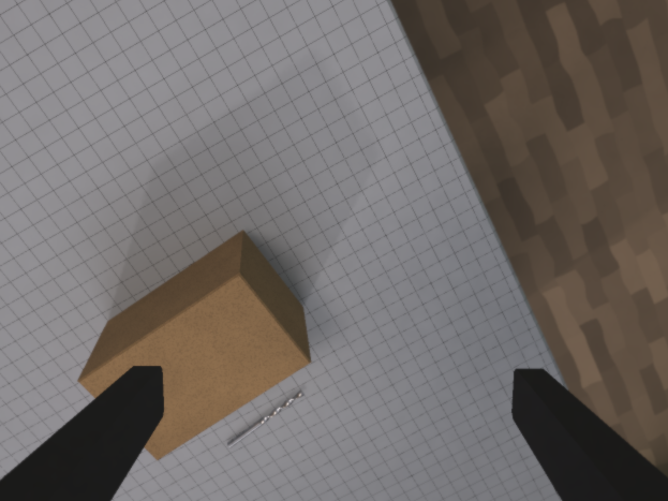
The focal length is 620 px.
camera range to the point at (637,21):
96.2 centimetres.
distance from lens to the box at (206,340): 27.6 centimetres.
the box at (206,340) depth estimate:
27.6 centimetres.
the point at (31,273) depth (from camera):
31.8 centimetres.
